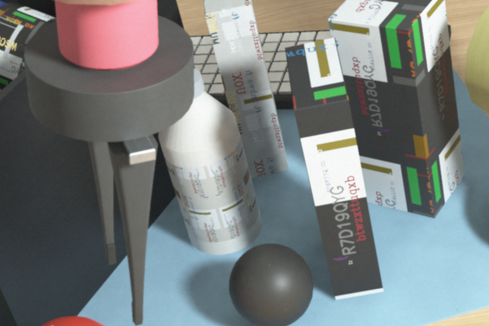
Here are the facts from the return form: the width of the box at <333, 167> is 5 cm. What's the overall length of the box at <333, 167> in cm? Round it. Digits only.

27

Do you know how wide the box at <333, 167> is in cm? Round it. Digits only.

5

